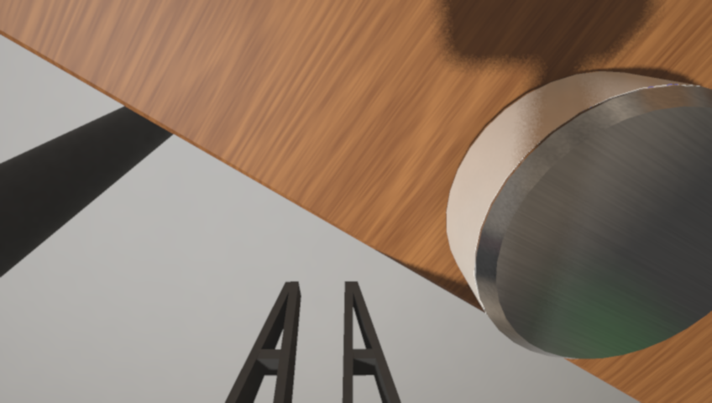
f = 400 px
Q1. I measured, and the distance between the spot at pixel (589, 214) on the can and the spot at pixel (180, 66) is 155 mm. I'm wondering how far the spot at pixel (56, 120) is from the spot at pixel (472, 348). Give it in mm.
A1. 2015

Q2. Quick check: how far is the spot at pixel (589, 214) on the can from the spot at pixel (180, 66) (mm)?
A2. 155

